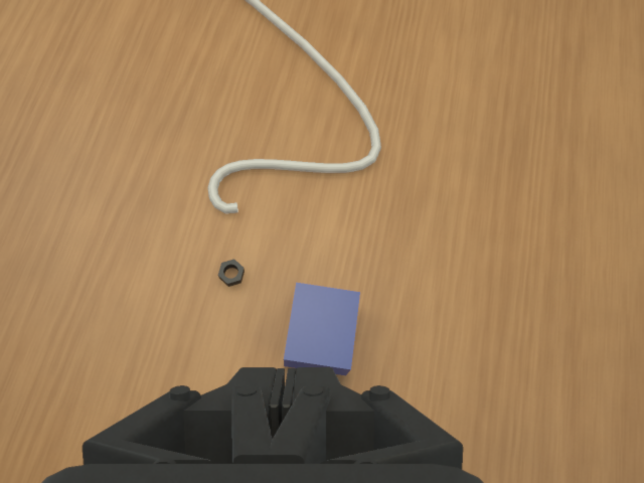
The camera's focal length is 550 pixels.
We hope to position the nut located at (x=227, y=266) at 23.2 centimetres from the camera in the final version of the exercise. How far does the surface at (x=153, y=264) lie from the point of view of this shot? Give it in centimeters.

31.1 centimetres

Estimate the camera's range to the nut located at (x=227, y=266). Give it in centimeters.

30.8 centimetres

